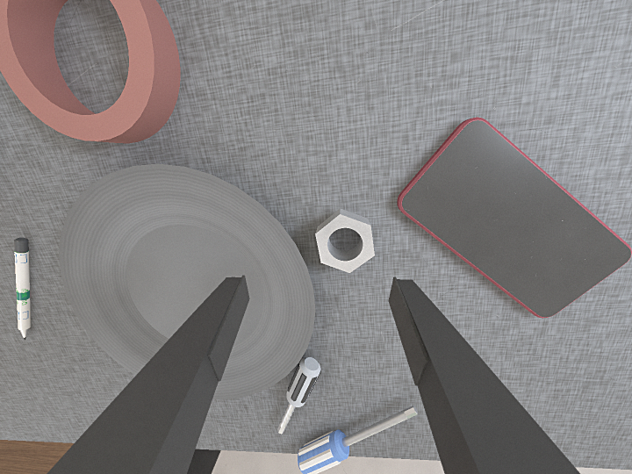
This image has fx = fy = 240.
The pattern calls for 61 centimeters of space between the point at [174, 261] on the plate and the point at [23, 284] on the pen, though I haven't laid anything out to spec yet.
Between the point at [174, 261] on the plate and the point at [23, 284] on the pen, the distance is 16.1 centimeters.
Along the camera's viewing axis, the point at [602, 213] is 16.2 centimeters out.
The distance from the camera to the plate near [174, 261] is 20.4 centimeters.
